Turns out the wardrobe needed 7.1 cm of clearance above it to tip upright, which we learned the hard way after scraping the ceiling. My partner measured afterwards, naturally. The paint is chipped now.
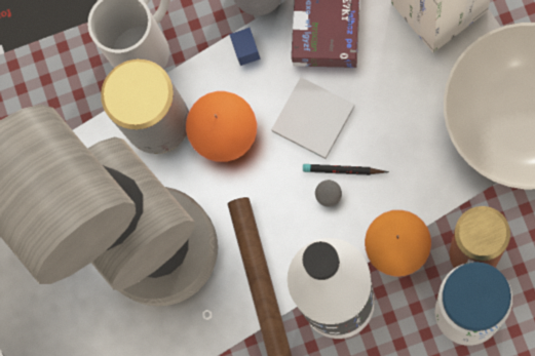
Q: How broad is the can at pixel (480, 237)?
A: about 5.4 cm
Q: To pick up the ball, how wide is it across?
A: about 2.7 cm
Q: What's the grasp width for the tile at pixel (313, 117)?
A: about 6.8 cm
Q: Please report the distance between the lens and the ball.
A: about 126.2 cm
